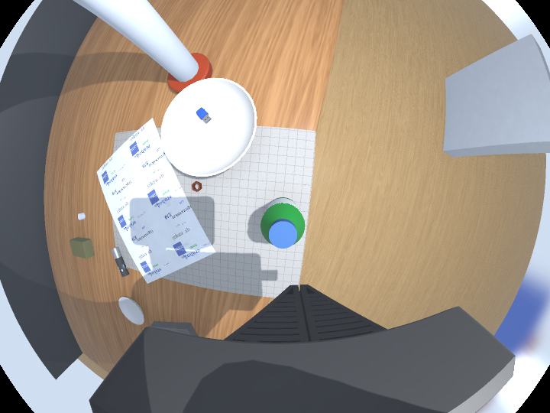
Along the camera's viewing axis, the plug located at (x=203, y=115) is 29.9 cm out.
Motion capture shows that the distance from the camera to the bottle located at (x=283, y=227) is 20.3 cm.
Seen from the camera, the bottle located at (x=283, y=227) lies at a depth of 20.3 cm.
